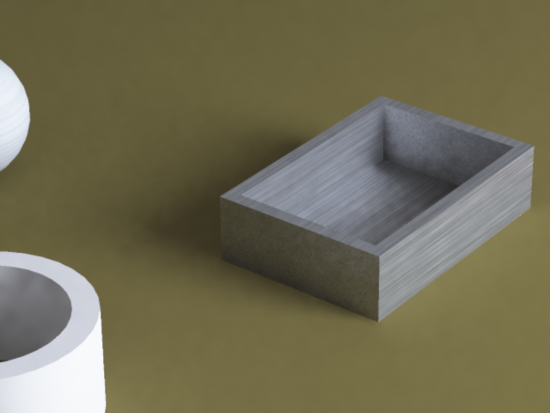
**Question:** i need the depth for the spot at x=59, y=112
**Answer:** 1.114 m from the camera.

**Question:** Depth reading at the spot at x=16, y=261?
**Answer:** It's about 0.888 m away.

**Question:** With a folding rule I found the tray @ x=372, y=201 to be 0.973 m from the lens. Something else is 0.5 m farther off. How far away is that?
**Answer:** It works out to 1.473 m.

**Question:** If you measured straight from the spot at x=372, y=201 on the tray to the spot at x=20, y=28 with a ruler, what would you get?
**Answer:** It comes to 0.272 m.

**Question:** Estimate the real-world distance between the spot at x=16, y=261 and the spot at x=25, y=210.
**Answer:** It comes to 0.13 m.

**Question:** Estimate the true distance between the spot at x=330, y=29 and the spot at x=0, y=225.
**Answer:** It comes to 0.262 m.

